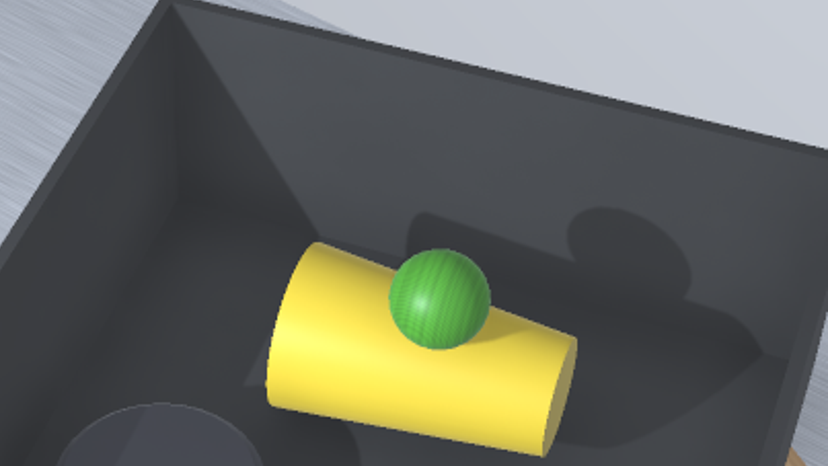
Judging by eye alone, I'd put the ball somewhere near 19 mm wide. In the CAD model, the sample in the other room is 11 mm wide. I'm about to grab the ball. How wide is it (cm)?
Around 3.8 cm
